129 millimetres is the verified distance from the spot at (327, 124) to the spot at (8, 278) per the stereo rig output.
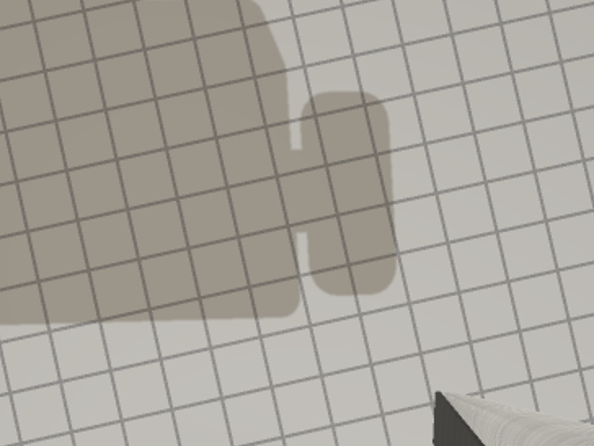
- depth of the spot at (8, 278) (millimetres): 282
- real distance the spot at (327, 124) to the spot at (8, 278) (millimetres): 129
